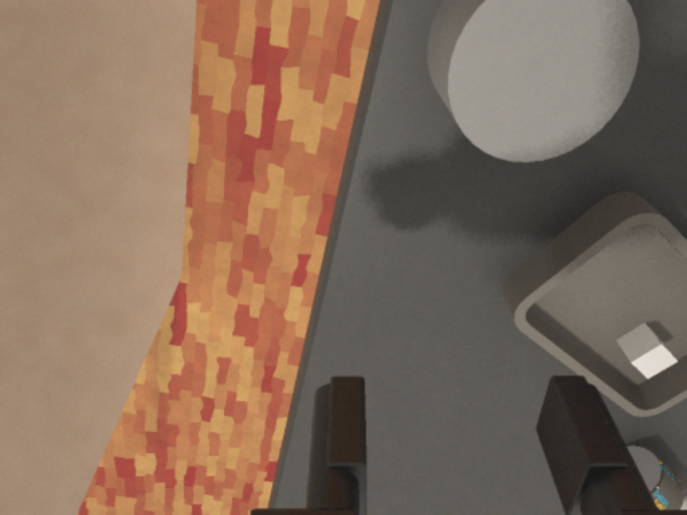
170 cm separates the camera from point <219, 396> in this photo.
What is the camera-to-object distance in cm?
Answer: 170 centimeters
